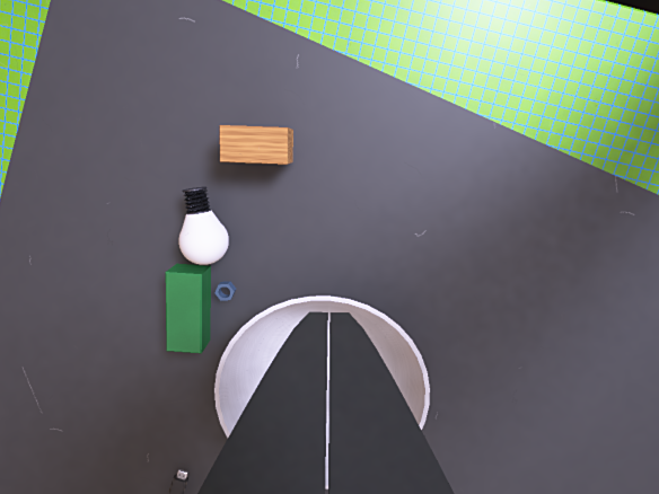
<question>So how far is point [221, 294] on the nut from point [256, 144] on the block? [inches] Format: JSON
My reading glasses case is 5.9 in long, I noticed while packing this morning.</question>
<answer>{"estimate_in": 4.8}</answer>
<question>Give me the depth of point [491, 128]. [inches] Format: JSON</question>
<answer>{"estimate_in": 11}</answer>
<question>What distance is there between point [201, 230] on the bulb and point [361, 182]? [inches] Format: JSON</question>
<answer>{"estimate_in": 4.6}</answer>
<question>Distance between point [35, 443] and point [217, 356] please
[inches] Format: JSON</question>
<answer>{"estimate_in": 6.9}</answer>
